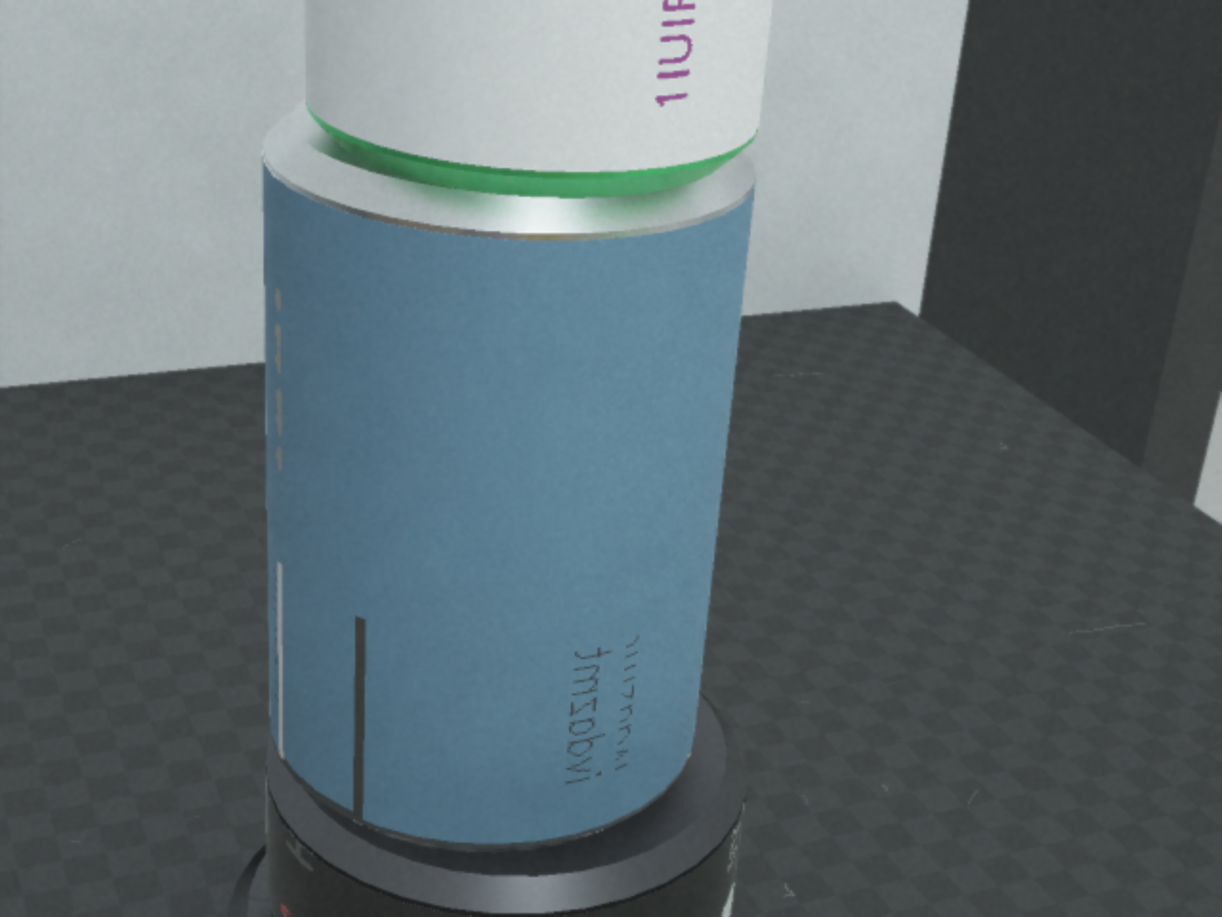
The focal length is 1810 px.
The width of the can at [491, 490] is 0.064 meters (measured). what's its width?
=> 0.064 meters.
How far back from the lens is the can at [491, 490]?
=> Around 0.231 meters.
